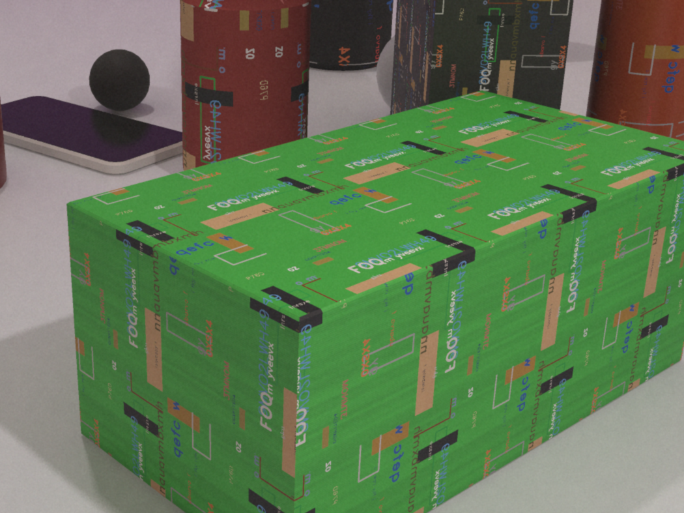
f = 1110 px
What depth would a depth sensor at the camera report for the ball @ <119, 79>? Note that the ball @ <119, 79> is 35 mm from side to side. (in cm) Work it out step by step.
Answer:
Real size = 3.5 cm (your figure)
Opposite edges: (89, 79), (149, 79)
Apparent size = 149 − 89 = 60 px
Distance from the camera = focal length × real size ÷ apparent size = 1110 × 3.5 ÷ 60 = 64.8 cm
